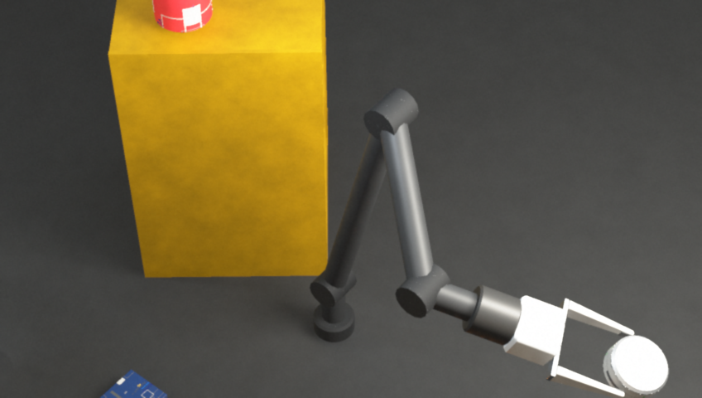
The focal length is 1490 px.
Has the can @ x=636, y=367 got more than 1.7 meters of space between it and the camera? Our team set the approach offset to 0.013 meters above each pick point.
yes
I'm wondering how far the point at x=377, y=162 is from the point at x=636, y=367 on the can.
0.5 meters
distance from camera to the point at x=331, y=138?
2.8 meters
